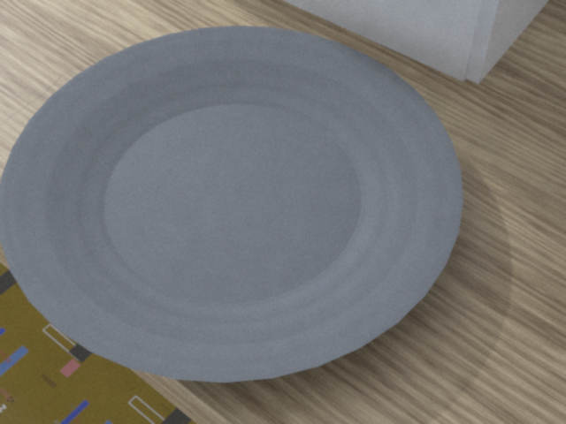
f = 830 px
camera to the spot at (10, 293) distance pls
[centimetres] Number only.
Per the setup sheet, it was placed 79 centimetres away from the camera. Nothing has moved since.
79
